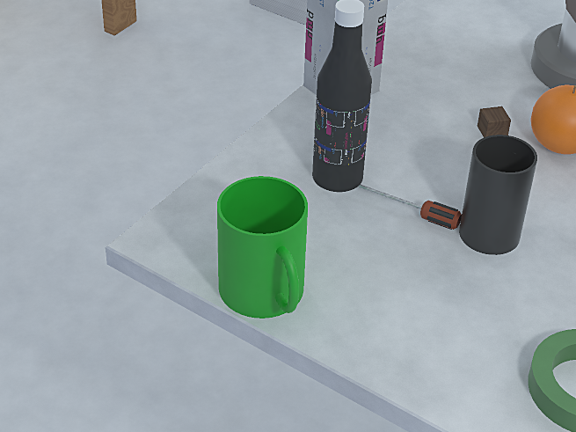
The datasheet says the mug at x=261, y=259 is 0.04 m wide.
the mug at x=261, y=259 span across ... 0.04 m.
